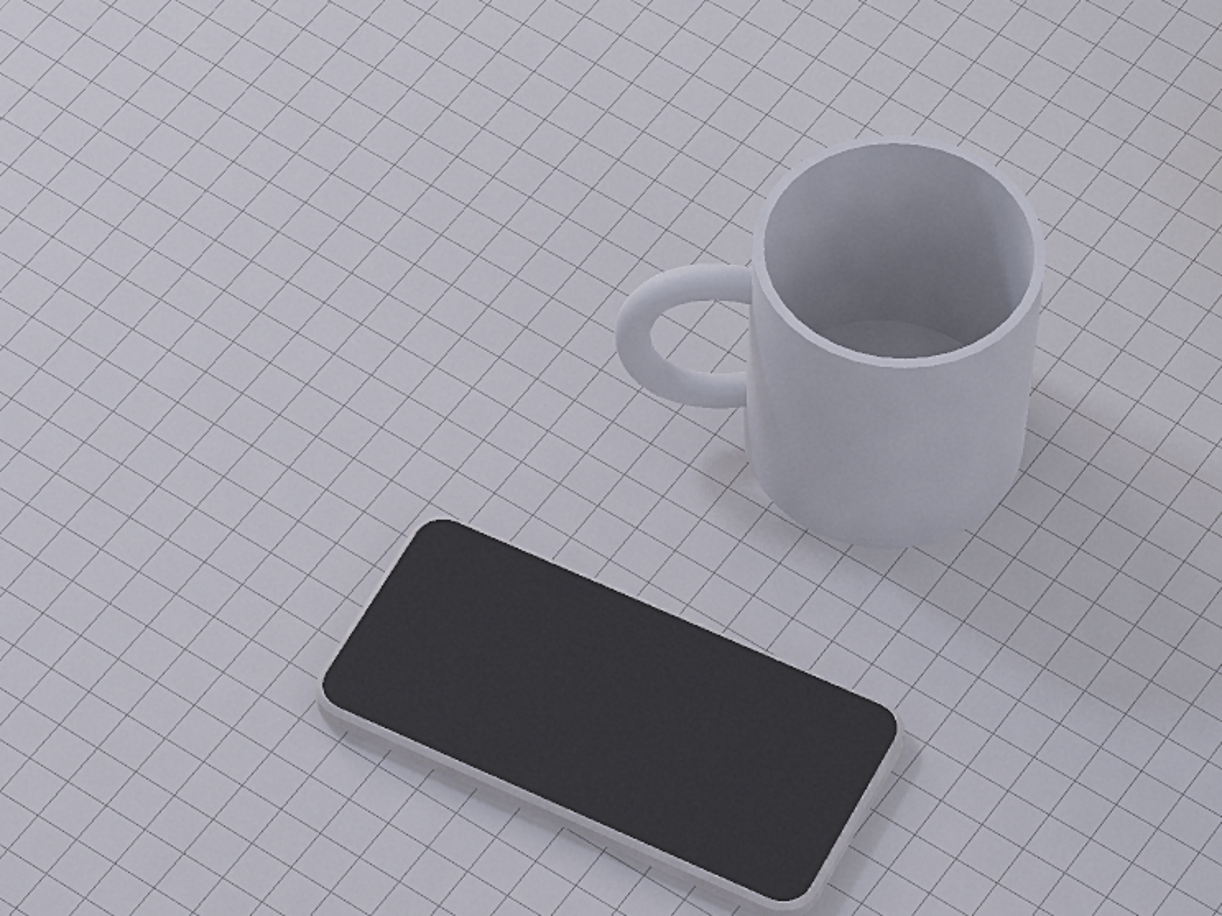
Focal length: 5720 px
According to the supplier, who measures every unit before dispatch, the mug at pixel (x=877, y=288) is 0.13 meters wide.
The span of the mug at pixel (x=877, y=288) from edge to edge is 0.13 meters.
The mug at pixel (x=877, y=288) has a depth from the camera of 2.08 meters.
